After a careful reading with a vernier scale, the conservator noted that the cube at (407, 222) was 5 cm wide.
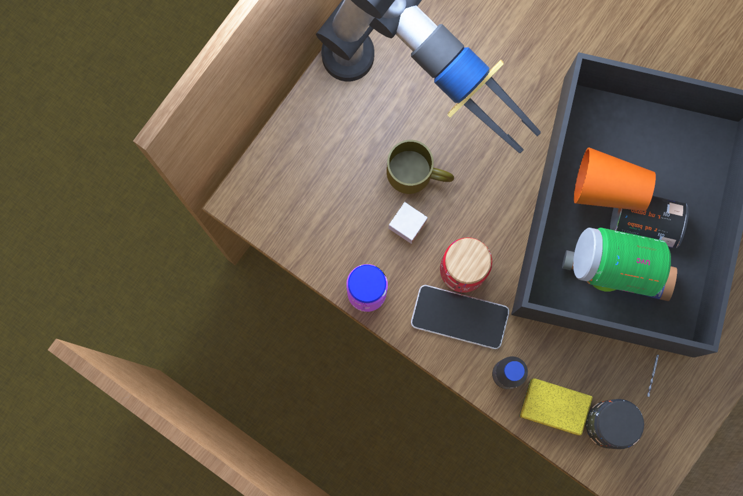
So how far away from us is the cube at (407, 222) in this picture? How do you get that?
Physical size = 5.0 cm, as given
Opposite edges: (396, 215), (419, 230)
Apparent size = sqrt((419 - 396)^2 + (230 - 215)^2) = 27 px
Focal length ≈ 1550 px
Depth = focal length * physical size / apparent size = 1550 * 5.0 / 27 = 287.0 cm
